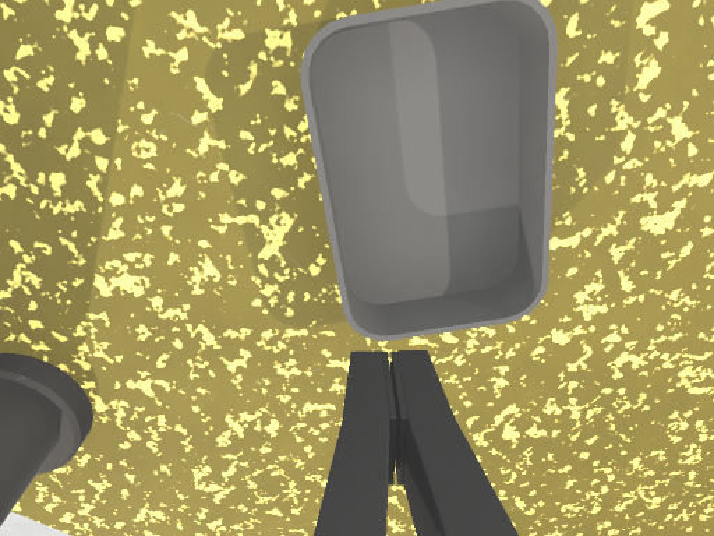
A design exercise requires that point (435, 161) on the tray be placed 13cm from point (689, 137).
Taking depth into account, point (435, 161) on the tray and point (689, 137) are 14.2cm apart.
